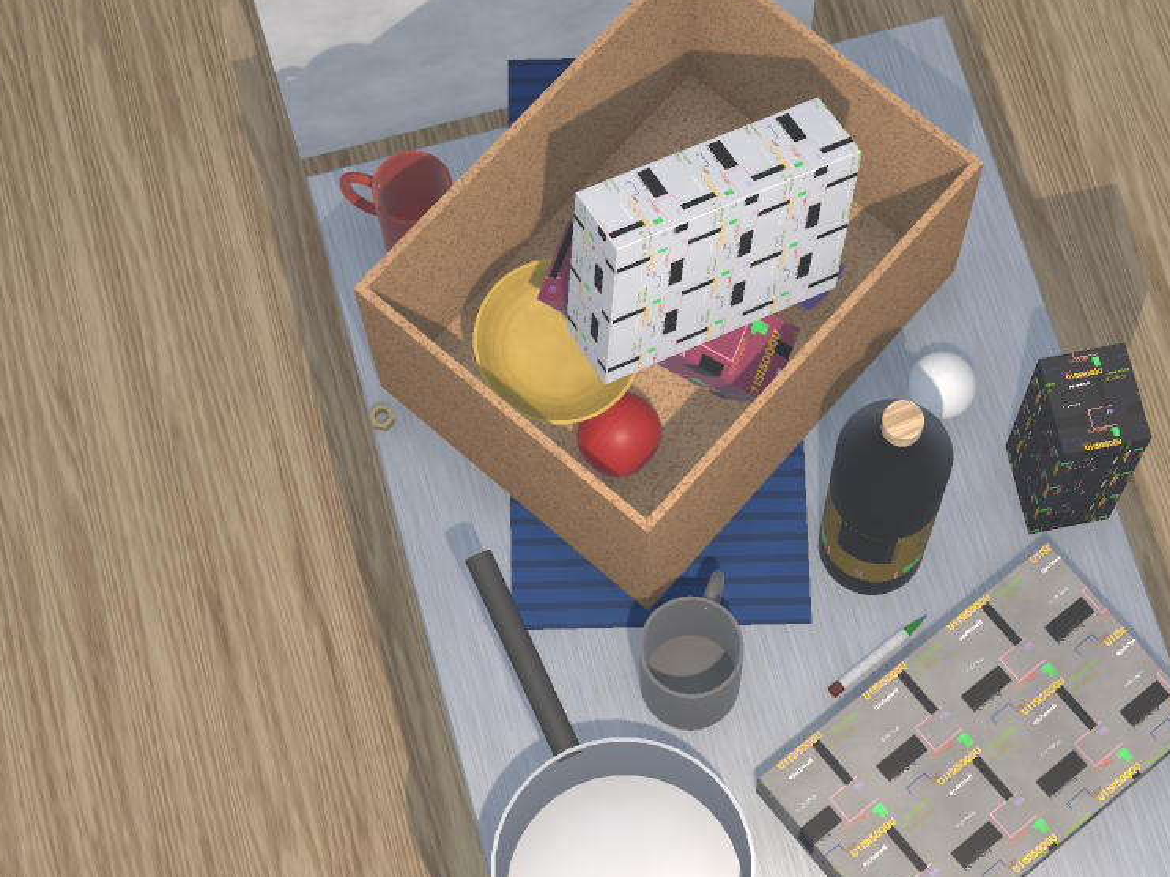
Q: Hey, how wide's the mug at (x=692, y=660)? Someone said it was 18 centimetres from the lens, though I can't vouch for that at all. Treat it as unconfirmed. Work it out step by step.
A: Depth ≈ 218.3 cm
Endpoints: (640, 651), (742, 651)
Size in the image = 742 - 640 = 102 px
Focal length ≈ 2700 px
Actual size = depth × size in the image / focal length = 218.3 × 102 / 2700 = 8.2 cm
